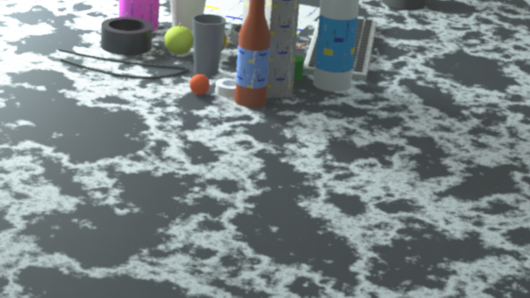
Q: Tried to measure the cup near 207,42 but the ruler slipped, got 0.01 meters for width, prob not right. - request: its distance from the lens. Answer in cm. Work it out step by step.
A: Real span: about 5.6 cm
Endpoints: (193, 45), (222, 45)
Span in pixels = 222 - 193 = 29 px
Focal length: about 1420 px
Distance from the camera = focal length * real span / span in pixels = 1420 * 5.6 / 29 = 274.2 cm
